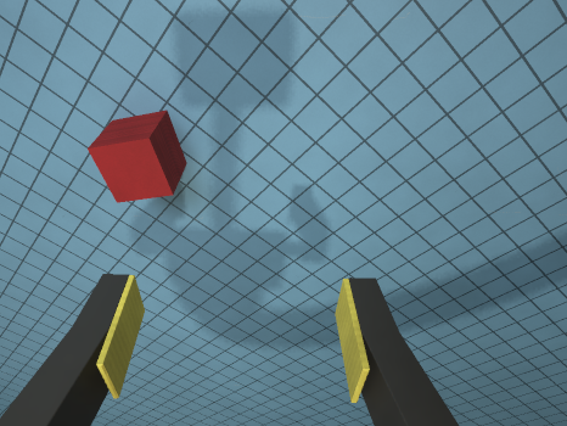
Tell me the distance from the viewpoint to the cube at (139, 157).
19.1 cm
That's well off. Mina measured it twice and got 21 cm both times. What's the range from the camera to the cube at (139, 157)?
21 cm
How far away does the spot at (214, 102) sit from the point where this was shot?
23 cm
